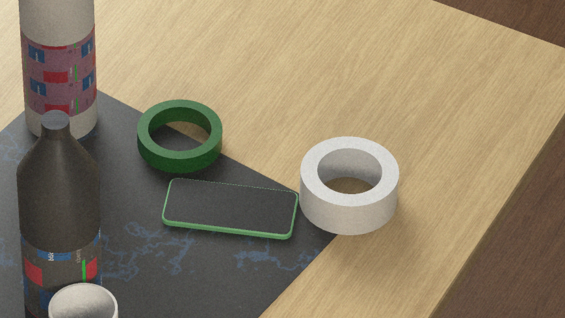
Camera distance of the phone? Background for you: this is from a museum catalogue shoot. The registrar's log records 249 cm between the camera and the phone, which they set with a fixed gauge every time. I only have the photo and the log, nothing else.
249 cm

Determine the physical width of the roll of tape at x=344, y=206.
9 cm

